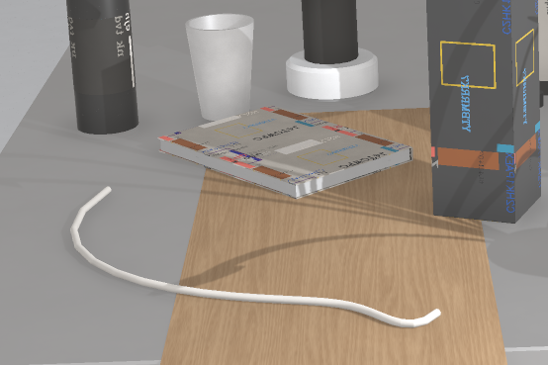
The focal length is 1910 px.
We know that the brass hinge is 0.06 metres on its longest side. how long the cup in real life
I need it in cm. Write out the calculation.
Depth ≈ 188.7 cm
Edges: (218, 14), (236, 114)
Span in pixels = √((236 − 218)² + (114 − 14)²) = 102 px
Real span = depth × span in pixels / focal length = 188.7 × 102 / 1910 = 10.1 cm
